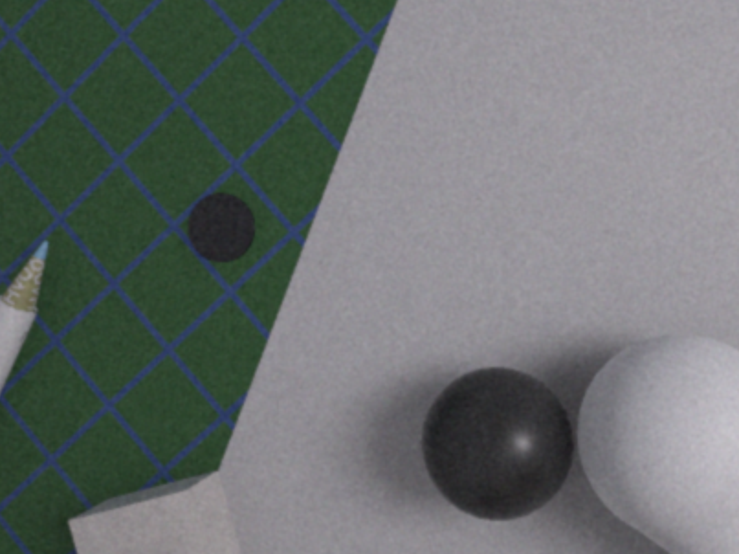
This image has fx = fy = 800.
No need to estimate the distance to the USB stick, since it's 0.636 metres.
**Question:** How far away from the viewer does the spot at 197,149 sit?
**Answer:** 0.265 metres

